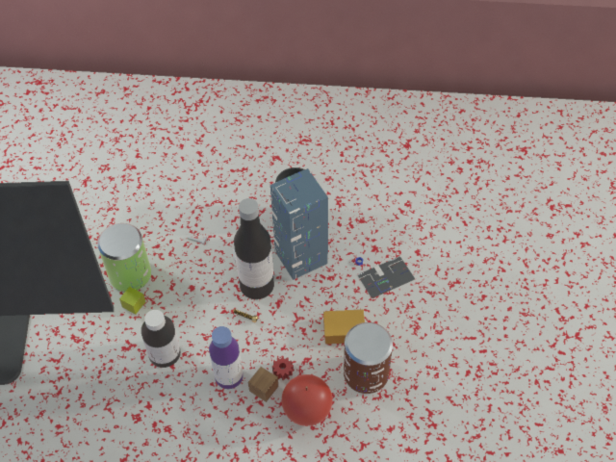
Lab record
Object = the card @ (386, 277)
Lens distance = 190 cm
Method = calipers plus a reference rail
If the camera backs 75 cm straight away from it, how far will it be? 265 cm
